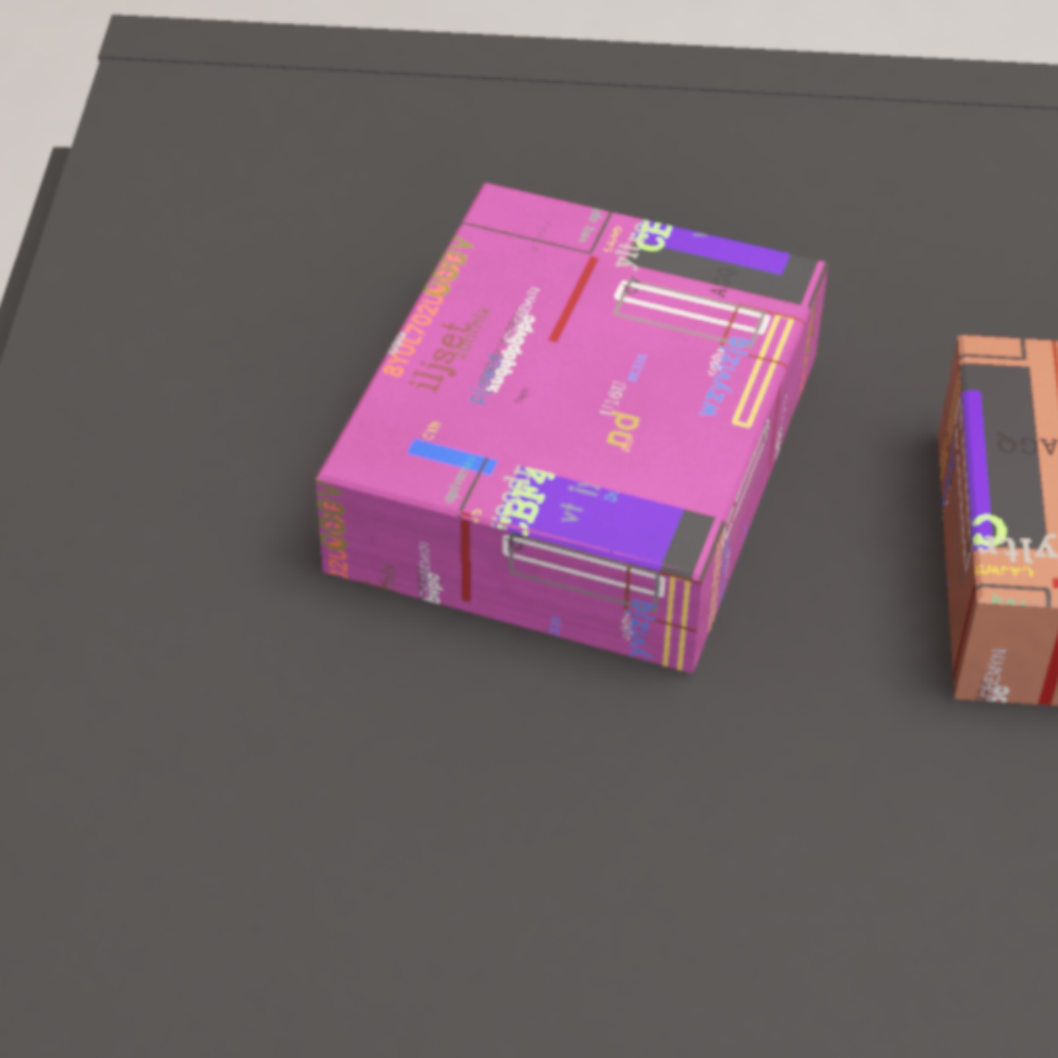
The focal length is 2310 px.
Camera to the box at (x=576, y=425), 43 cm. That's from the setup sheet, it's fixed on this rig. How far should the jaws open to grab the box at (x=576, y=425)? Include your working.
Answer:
Depth = 43.0 cm, as given
Edges: (380, 363), (769, 470)
Size in pixels = √((769 - 380)² + (470 - 363)²) = 403 px
Real size = depth · size in pixels / focal length = 43.0 · 403 / 2310 = 7.5 cm
